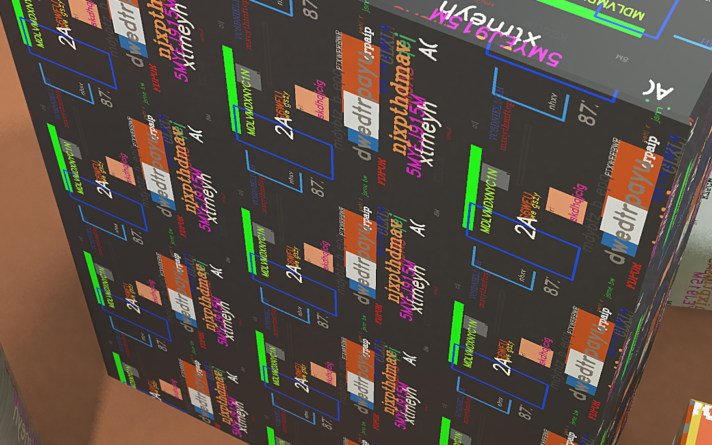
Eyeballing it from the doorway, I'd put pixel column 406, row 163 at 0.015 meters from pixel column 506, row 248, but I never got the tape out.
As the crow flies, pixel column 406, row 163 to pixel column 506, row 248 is 0.026 meters.
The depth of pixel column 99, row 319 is 0.392 meters.
